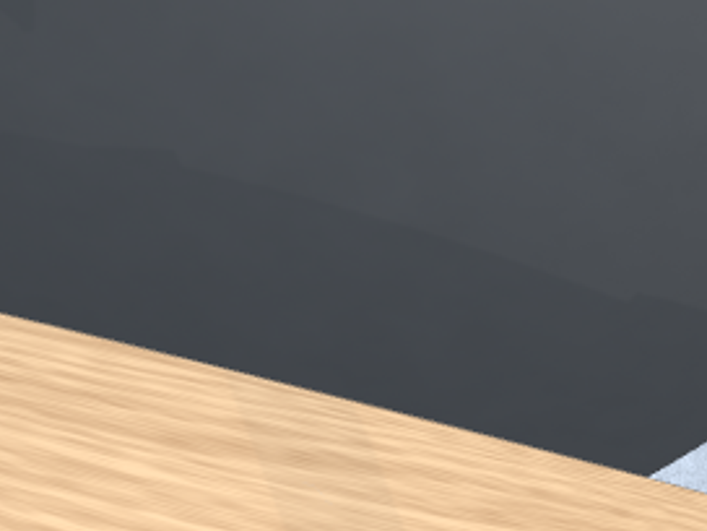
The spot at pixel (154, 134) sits 42.3cm from the camera.
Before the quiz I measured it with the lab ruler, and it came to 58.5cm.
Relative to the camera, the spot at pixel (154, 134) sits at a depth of 58.5cm.
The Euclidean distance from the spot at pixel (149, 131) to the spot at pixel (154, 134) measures 0.5cm.
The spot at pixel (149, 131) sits 58.3cm from the camera.
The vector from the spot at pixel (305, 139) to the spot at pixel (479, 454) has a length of 32.3cm.
